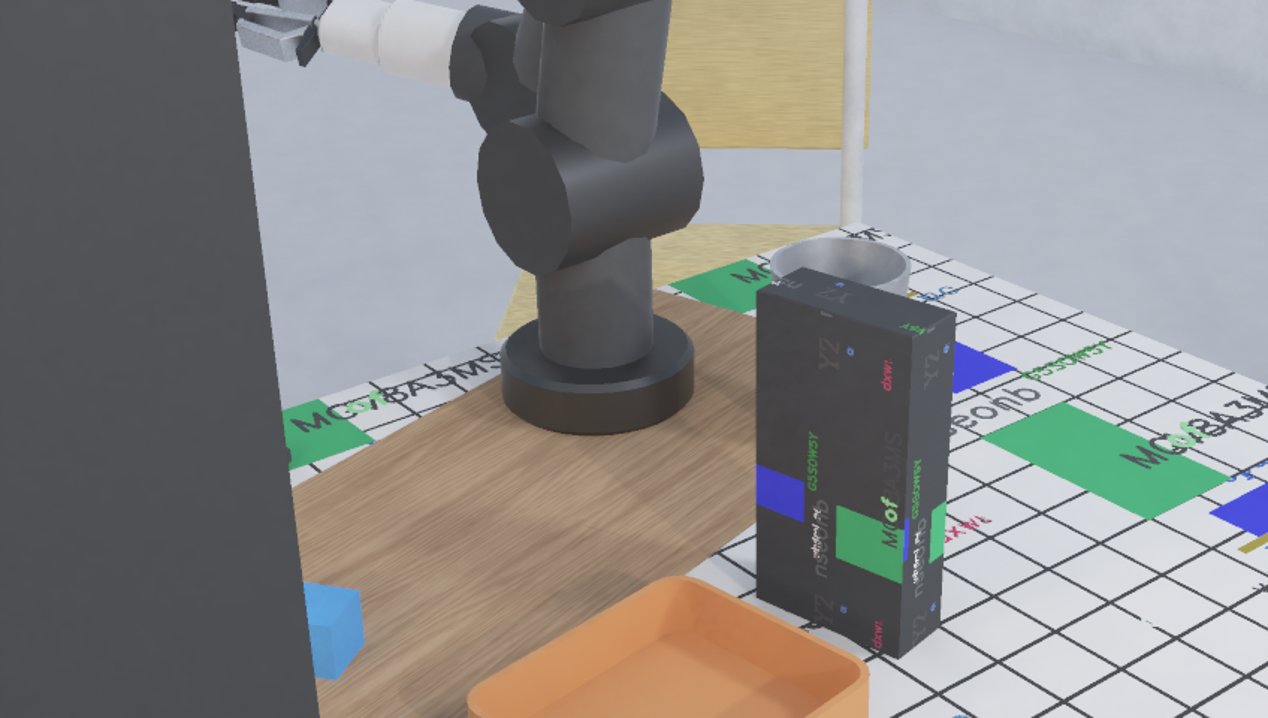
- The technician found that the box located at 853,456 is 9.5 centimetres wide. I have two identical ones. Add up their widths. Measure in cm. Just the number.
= 19
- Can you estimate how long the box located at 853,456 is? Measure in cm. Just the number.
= 17.9
